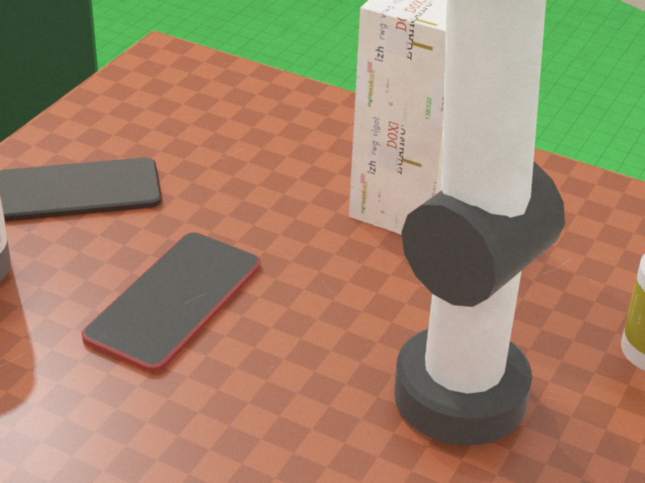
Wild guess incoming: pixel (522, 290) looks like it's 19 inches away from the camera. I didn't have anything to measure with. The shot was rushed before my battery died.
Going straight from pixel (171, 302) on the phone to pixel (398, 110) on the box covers 9 inches.
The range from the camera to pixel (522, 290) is 40 inches.
